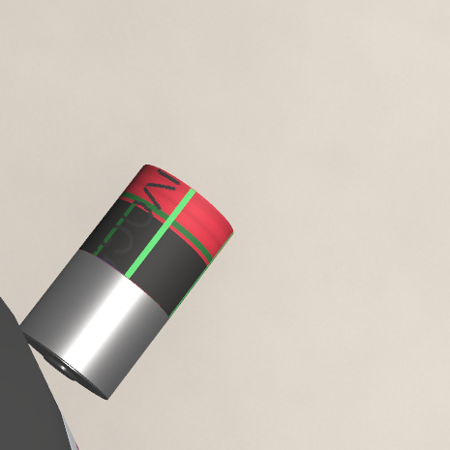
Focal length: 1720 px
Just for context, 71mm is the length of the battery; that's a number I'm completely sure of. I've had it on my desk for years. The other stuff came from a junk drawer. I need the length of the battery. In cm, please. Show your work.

Actual span = 7.1 cm (from the question)
There's nothing to calculate: the length is 7.1 cm.
